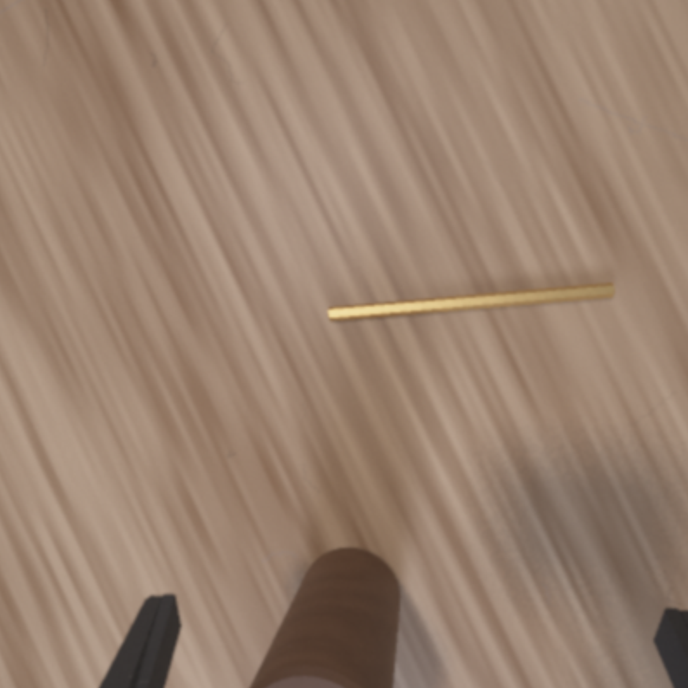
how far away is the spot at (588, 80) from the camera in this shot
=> 0.168 m
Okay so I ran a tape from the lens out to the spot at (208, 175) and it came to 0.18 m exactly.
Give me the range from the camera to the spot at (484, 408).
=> 0.172 m
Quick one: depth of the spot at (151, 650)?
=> 0.1 m
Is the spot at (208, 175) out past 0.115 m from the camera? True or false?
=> True
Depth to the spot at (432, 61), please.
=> 0.173 m
